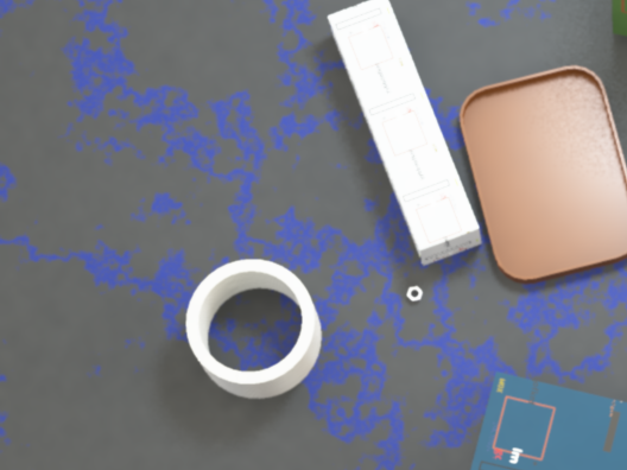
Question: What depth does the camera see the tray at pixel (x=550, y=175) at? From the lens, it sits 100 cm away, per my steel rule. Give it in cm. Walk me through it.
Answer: Distance from the camera = 100.0 cm (as stated)
So the depth is 100.0 cm.
